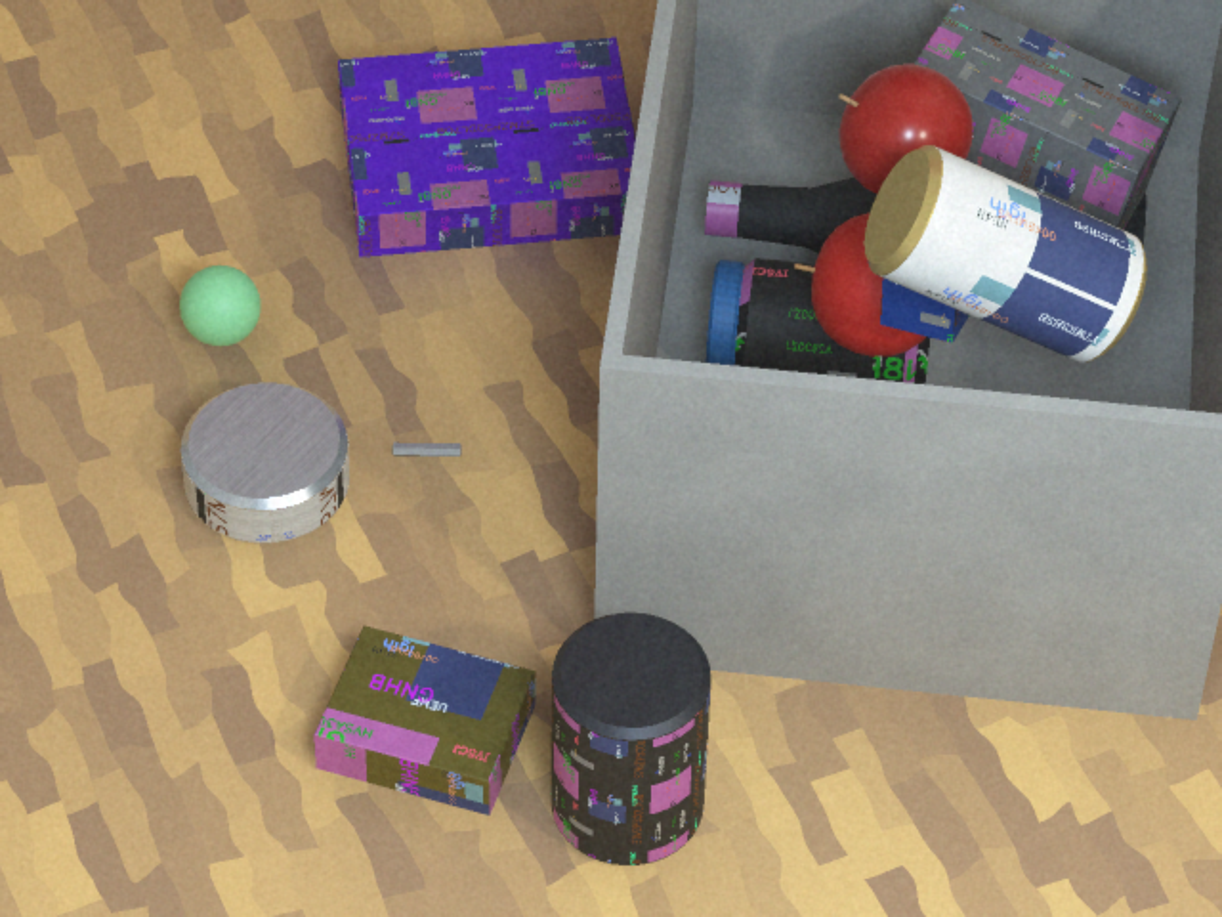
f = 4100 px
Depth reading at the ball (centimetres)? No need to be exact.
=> 214 cm
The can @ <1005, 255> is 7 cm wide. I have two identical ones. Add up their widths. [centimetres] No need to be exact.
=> 14 cm
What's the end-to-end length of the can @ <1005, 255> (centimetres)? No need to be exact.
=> 14 cm
